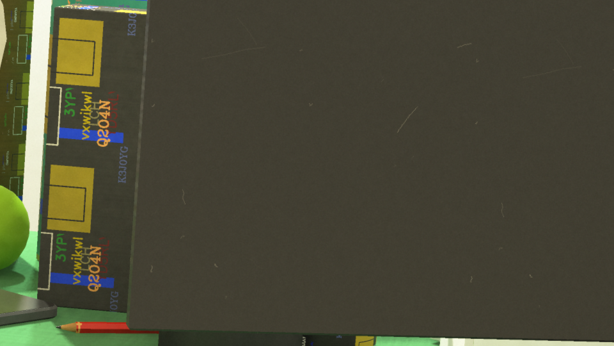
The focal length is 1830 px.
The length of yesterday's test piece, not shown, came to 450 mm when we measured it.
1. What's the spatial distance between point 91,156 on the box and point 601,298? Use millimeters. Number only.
512
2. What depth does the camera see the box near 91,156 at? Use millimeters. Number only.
1225
